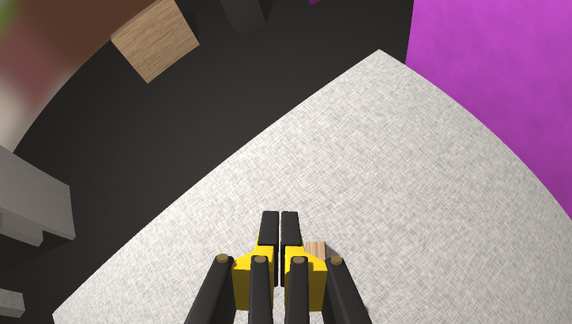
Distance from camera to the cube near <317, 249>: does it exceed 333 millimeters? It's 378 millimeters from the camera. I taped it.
yes
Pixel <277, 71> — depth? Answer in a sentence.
The depth is 2080 millimeters.
